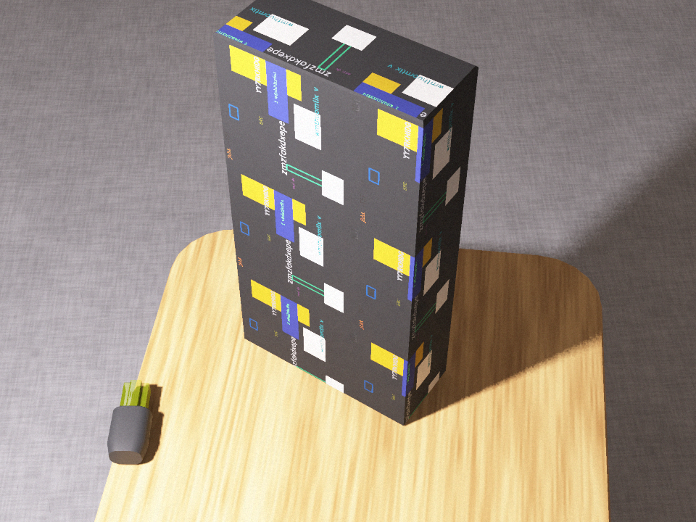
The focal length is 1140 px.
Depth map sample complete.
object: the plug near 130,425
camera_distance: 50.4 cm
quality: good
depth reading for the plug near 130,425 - 50.4 cm
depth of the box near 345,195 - 43.6 cm
